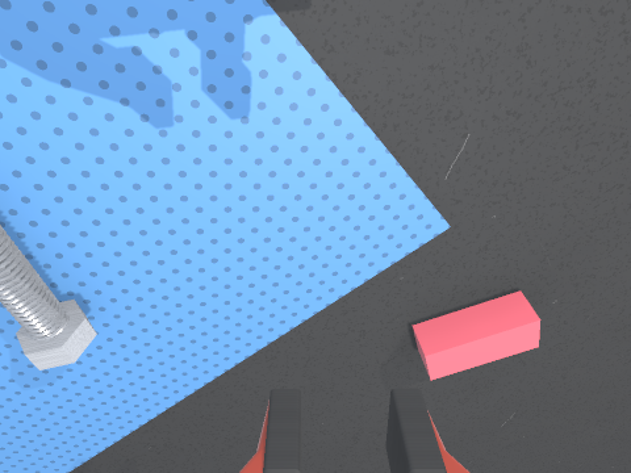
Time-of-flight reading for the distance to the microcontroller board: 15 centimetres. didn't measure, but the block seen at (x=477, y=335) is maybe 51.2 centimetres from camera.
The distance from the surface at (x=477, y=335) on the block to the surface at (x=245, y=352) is 15 centimetres.
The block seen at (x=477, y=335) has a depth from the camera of 30.7 centimetres.
